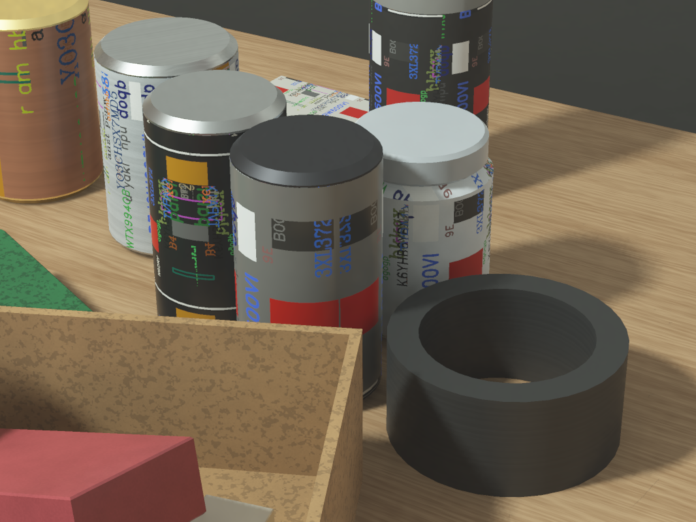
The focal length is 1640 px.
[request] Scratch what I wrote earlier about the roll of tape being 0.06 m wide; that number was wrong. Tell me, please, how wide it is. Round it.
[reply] 0.1 m
